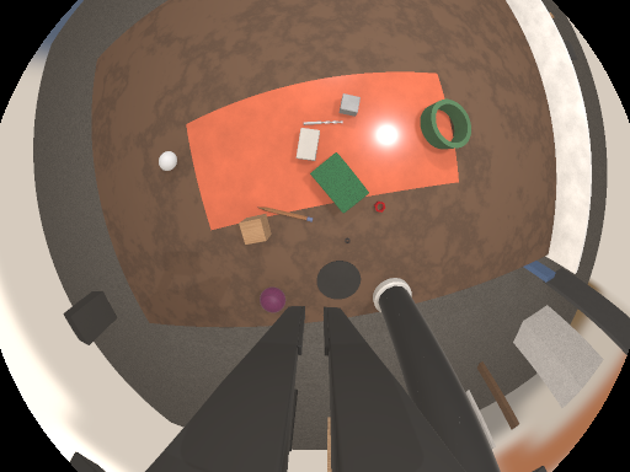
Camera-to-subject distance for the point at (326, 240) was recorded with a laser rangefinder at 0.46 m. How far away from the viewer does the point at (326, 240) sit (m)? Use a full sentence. Seen from the camera, the point at (326, 240) lies at a depth of 0.46 m.
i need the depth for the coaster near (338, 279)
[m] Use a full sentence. The camera sees the coaster near (338, 279) at a depth of 0.485 m.
